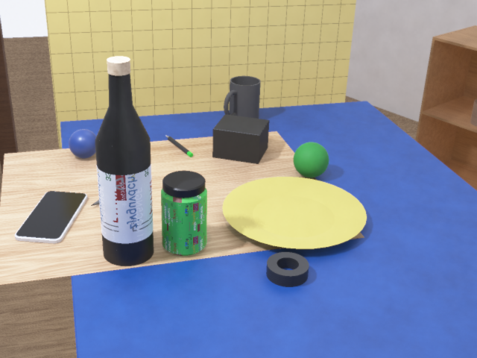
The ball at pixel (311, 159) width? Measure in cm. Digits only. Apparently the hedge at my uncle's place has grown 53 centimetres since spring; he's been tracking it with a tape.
6.4

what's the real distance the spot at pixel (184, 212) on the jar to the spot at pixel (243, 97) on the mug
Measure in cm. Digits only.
53.4

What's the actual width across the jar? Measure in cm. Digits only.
6.6

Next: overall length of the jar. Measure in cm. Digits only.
12.6

